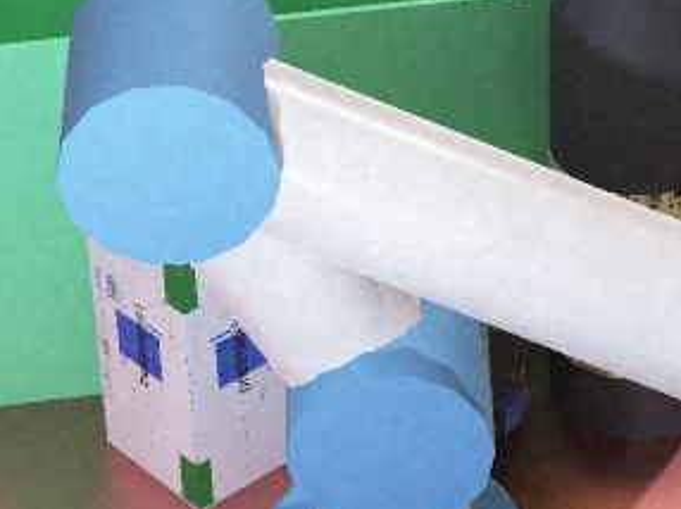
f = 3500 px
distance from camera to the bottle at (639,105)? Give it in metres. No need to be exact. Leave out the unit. 1.7
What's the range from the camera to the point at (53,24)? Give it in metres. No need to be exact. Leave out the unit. 2
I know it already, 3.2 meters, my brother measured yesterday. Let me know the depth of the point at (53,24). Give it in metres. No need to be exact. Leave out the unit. 3.2
